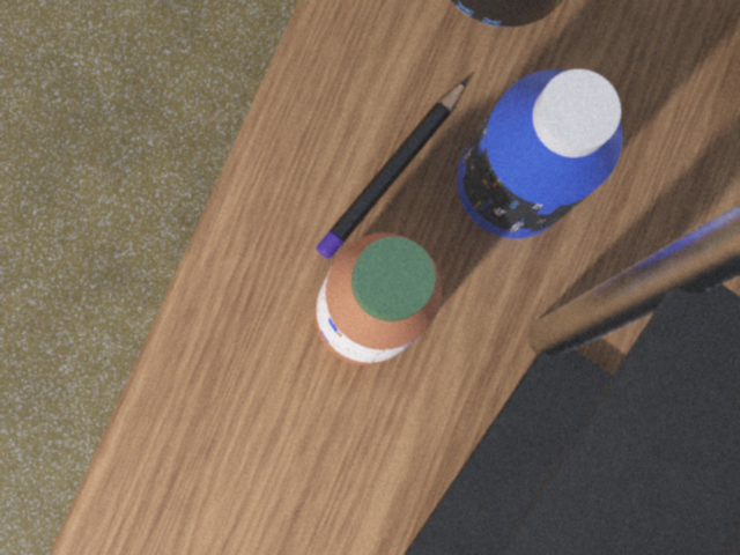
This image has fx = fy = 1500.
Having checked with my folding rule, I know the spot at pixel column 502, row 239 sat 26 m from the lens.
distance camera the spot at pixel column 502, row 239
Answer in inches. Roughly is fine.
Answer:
About 26 inches, going by the photo. Is 26 m a typo?
